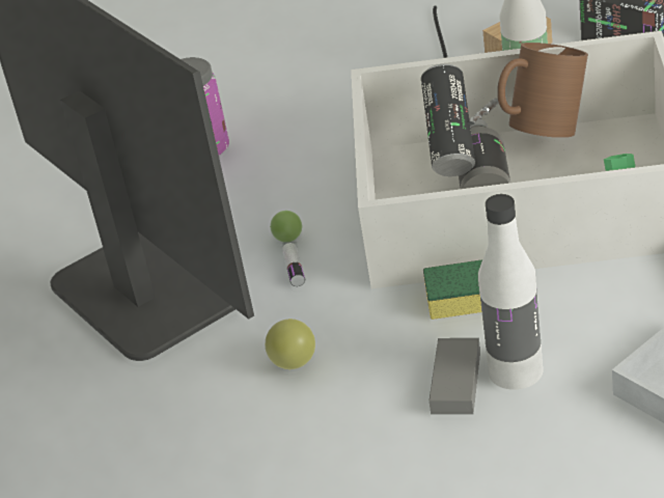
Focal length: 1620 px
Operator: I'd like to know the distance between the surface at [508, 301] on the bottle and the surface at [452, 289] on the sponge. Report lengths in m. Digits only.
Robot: 0.18
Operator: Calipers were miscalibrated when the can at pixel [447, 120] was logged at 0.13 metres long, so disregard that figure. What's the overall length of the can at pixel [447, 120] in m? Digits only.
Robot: 0.14
